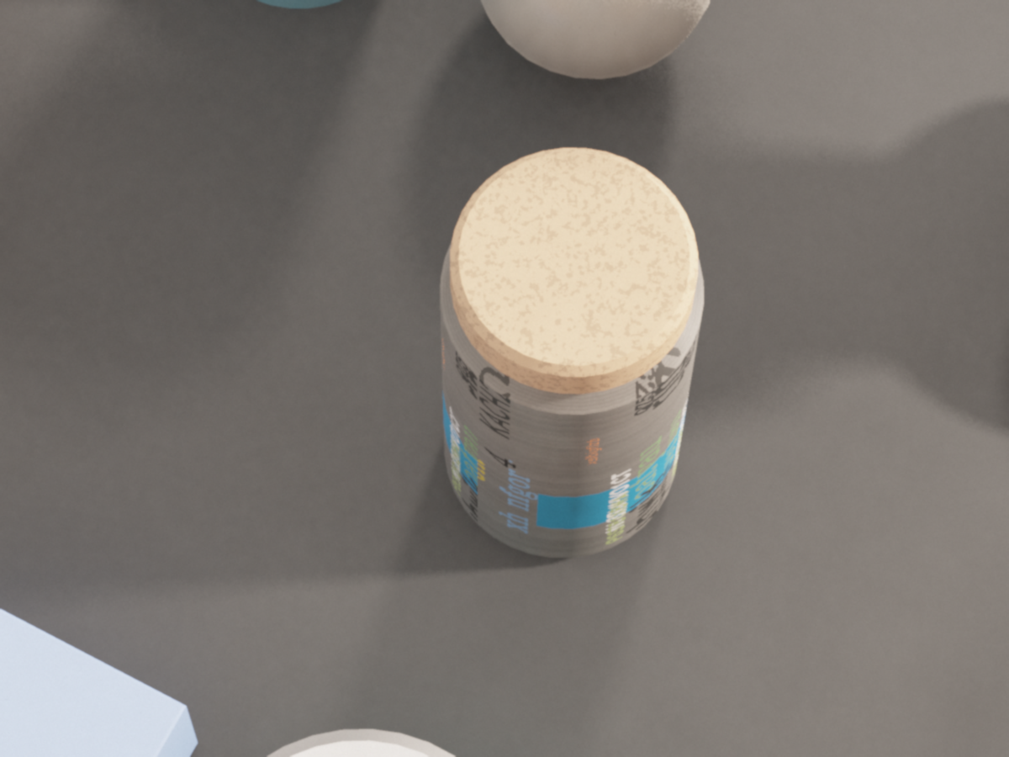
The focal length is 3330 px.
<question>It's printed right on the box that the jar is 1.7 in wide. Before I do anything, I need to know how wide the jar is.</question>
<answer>1.7 in.</answer>
